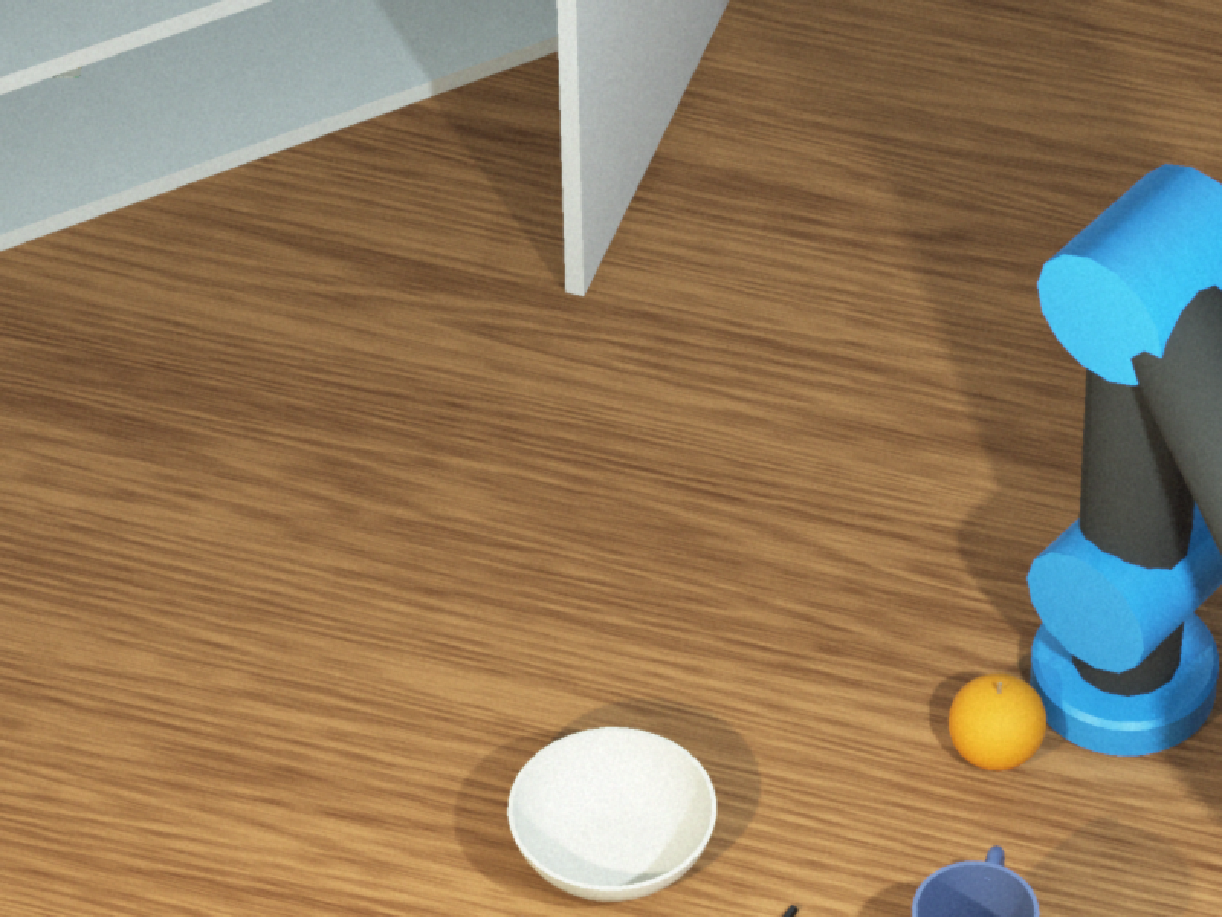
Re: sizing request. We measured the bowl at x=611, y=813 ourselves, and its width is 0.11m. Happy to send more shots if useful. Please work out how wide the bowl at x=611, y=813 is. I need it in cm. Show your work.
True size ≈ 11.0 cm (from the question)
There's nothing to calculate: the width is 11.0 cm.
